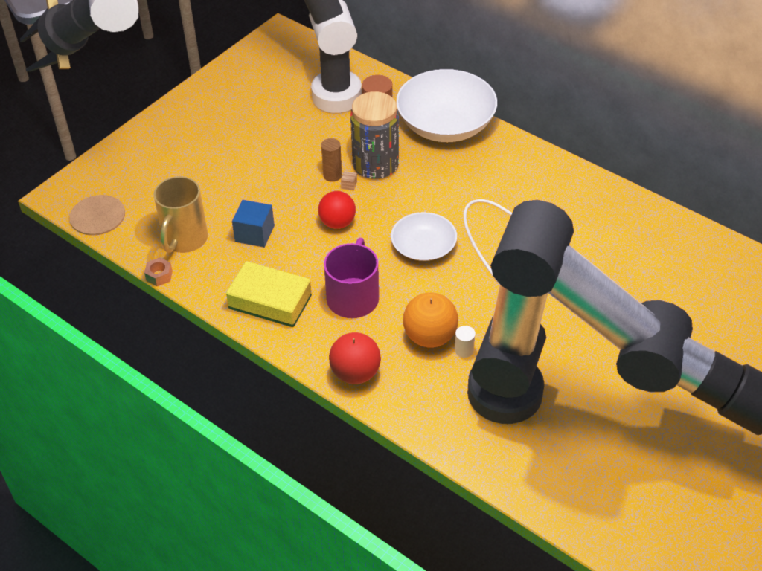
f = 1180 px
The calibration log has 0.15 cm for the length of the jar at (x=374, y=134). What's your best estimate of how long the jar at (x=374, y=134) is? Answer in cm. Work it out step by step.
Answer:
0.15 cm can't be right, so I'll go by the picture.
Depth ≈ 197.9 cm
Endpoints: (374, 91), (374, 178)
Apparent size = 178 − 91 = 87 px
Real size = depth × apparent size ÷ focal length = 197.9 × 87 ÷ 1180 = 14.6 cm
